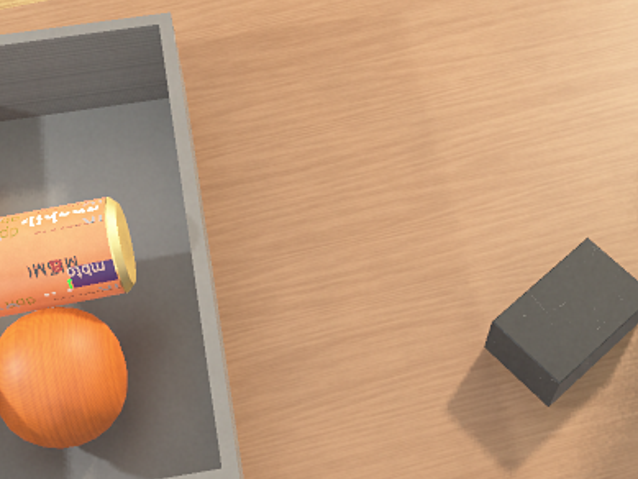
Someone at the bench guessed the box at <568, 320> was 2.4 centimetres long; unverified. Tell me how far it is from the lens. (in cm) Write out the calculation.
True span ~ 8.8 cm
Endpoints: (512, 372), (622, 268)
Apparent span = sqrt((622 - 512)**2 + (372 - 268)**2) = 151 px
Focal length ~ 1100 px
Distance = focal length * true span / apparent span = 1100 * 8.8 / 151 = 64.1 cm
